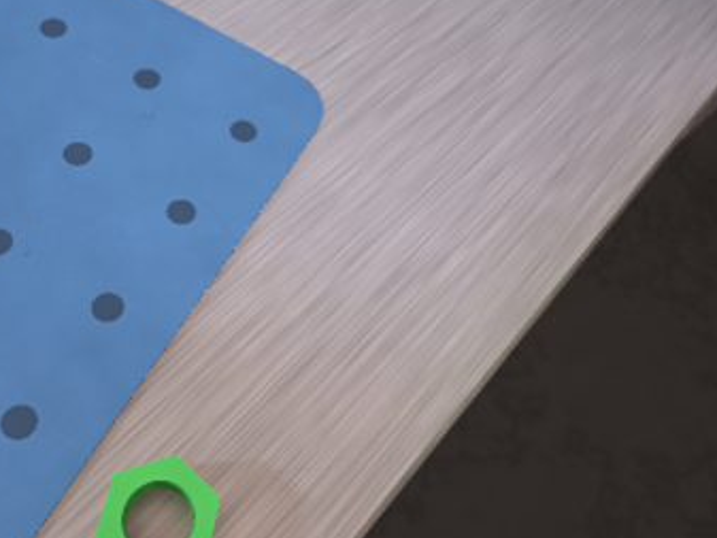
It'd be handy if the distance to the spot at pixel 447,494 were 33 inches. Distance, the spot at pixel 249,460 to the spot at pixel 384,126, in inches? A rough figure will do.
roughly 5 inches
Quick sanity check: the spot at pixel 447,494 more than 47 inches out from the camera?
No
